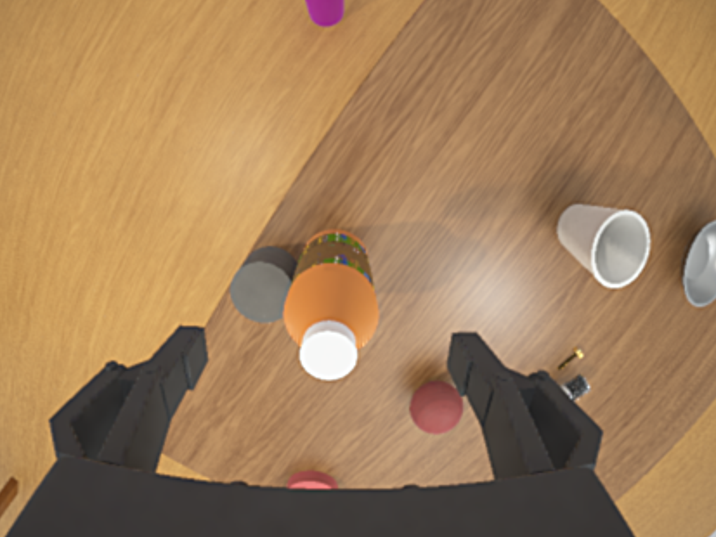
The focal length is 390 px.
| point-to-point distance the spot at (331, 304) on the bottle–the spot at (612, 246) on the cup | 28.3cm. |
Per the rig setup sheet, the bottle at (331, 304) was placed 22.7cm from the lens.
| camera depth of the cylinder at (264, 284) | 31.6cm. |
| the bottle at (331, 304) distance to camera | 22.7cm. |
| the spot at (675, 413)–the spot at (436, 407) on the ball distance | 45.6cm. |
